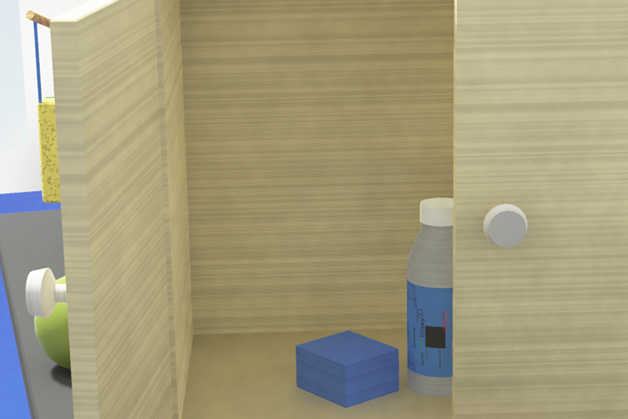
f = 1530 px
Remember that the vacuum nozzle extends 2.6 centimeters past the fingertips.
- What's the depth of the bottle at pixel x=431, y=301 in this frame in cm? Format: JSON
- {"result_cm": 106.5}
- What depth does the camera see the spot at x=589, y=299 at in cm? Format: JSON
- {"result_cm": 99.7}
